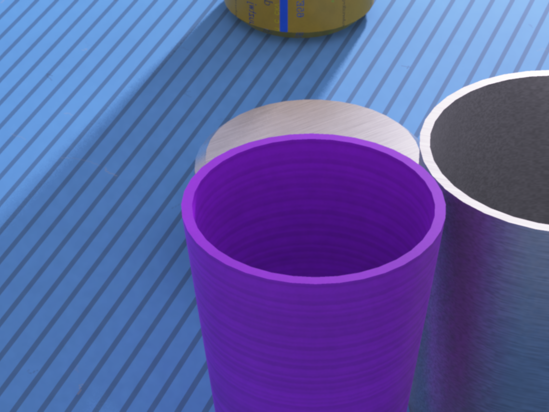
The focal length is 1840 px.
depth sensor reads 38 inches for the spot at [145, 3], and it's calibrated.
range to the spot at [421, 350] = 26 inches.
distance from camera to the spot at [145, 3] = 38 inches.
